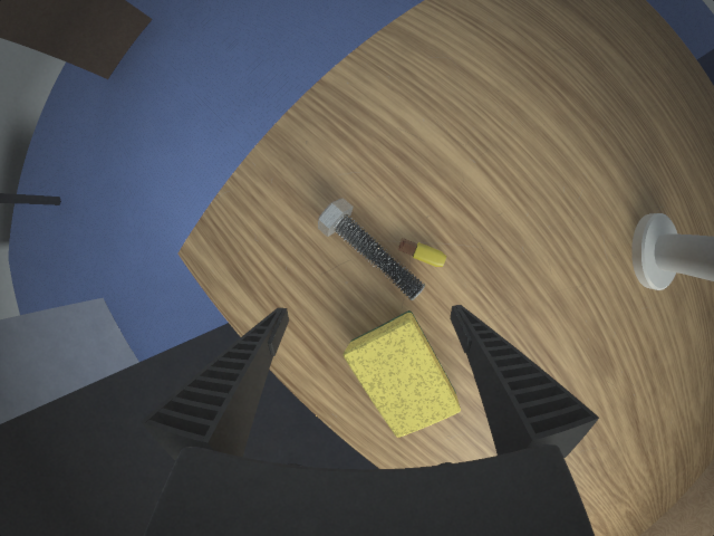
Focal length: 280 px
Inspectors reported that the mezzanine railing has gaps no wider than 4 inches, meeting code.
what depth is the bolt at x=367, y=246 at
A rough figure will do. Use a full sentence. The depth at the bolt at x=367, y=246 is 9 inches.
